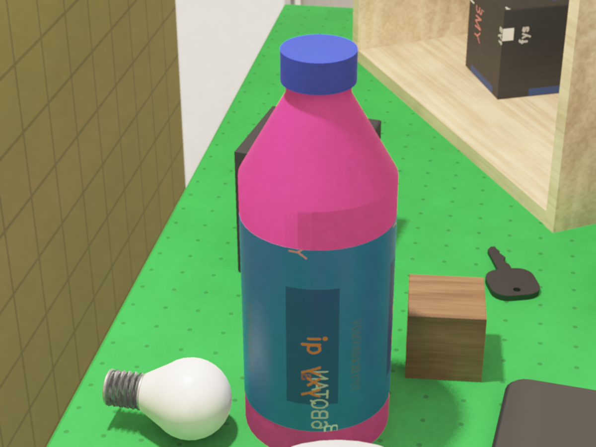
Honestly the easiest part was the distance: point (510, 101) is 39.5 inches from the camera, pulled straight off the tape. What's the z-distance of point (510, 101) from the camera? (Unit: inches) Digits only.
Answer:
39.5
